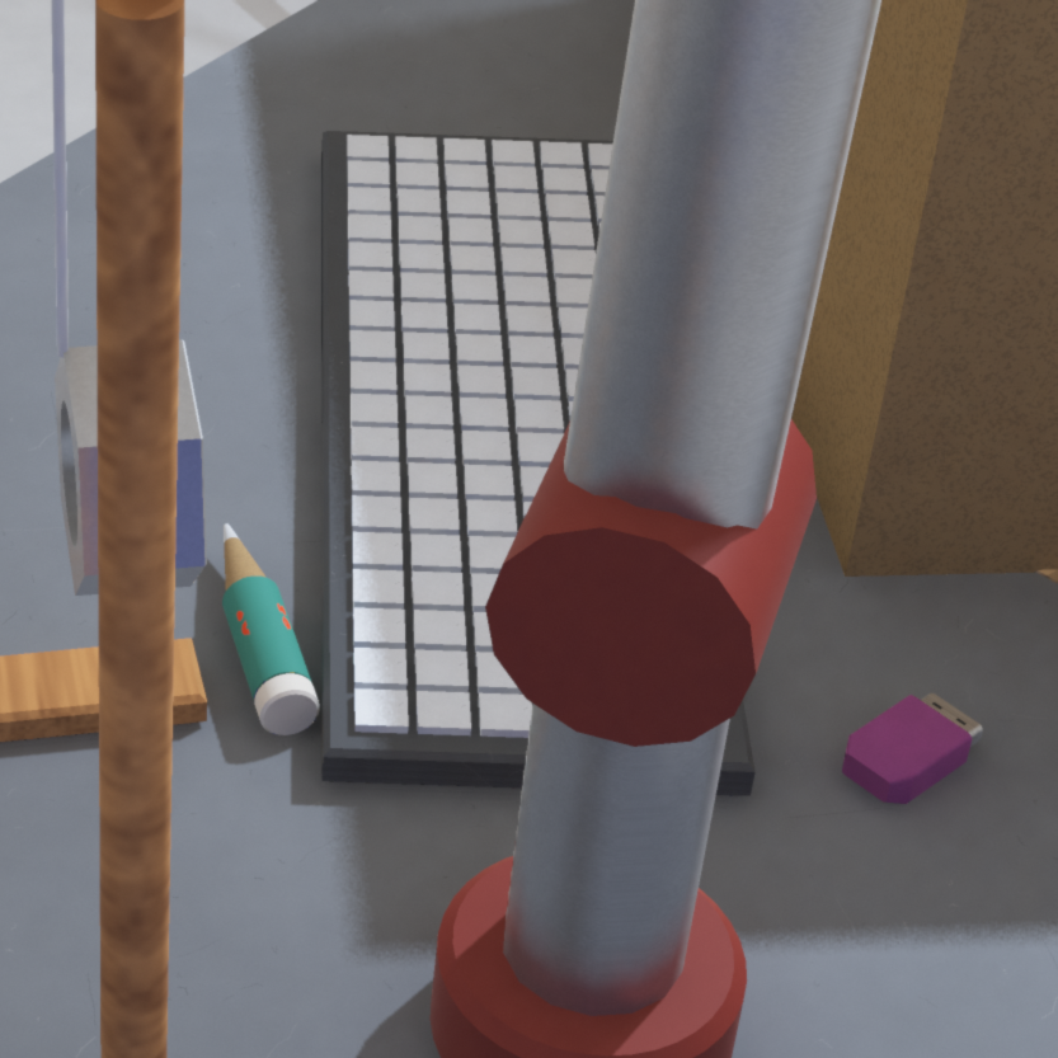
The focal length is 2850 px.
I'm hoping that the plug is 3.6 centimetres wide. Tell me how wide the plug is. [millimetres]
27
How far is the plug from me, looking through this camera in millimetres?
867
